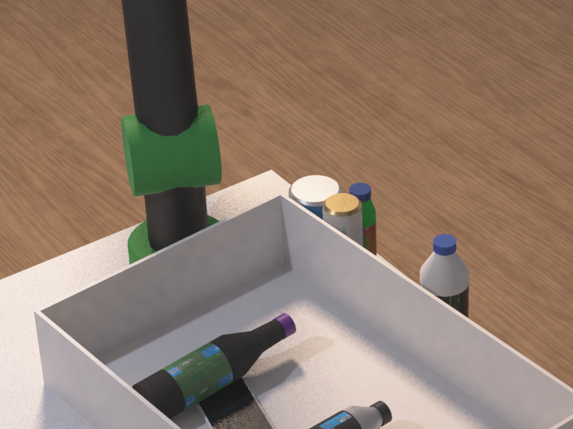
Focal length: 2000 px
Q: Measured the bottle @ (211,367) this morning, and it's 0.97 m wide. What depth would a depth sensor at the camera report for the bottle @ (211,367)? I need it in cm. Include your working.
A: 0.97 m can't be right, so I'll go by the picture.
Actual span ≈ 5.9 cm
Edges: (206, 343), (229, 384)
Span in the image = sqrt((229 - 206)^2 + (384 - 343)^2) = 47 px
Distance from the camera = focal length * actual span / span in the image = 2000 * 5.9 / 47 = 251.1 cm
